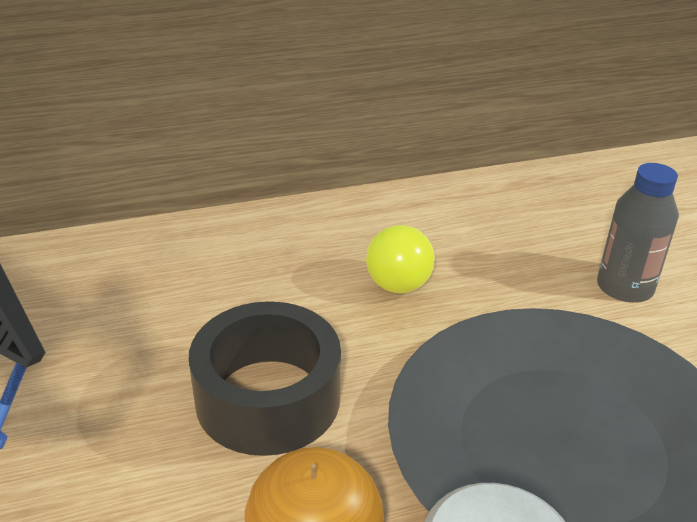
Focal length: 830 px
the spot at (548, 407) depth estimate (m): 0.598
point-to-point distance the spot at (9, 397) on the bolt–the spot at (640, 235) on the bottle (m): 0.492
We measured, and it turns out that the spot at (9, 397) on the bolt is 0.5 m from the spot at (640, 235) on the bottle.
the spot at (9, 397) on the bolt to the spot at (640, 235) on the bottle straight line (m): 0.5
